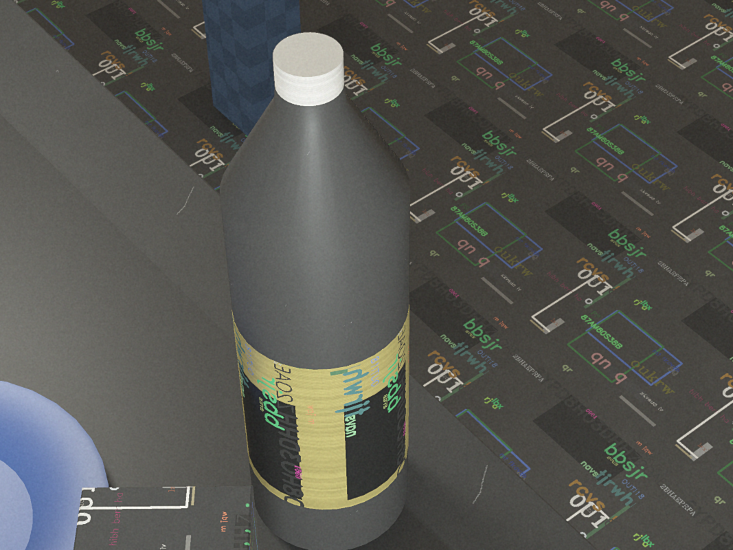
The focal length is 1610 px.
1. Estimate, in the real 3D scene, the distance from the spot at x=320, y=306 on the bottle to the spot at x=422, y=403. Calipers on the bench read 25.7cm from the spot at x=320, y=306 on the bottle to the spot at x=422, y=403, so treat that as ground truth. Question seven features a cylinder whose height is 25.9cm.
25.7cm
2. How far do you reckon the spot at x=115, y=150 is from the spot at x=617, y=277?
134.3cm
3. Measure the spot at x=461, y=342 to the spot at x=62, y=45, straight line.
97.4cm
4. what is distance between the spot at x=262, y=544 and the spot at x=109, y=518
26.7cm
